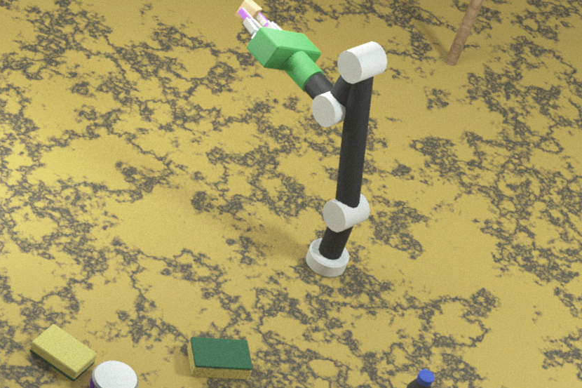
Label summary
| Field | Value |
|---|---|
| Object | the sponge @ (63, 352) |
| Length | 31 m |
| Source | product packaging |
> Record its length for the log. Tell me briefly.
Roughly 0.11 m. The 31 m figure must have the wrong number or unit.
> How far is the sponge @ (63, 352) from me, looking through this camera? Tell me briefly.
3.25 m, roughly.
